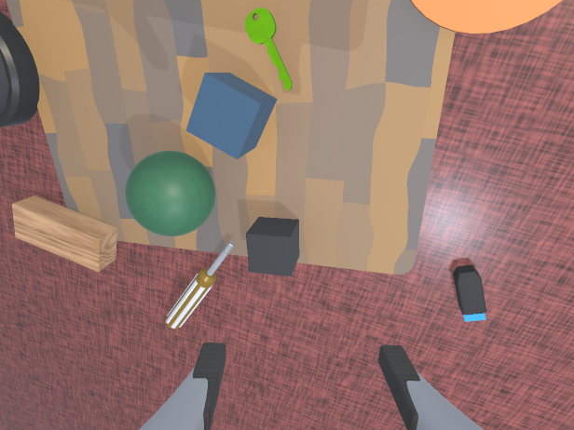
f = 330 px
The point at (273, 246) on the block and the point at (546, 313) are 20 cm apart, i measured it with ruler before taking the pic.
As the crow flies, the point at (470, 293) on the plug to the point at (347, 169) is 12 cm.
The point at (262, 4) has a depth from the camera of 20 cm.
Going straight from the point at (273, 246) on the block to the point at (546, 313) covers 20 cm.
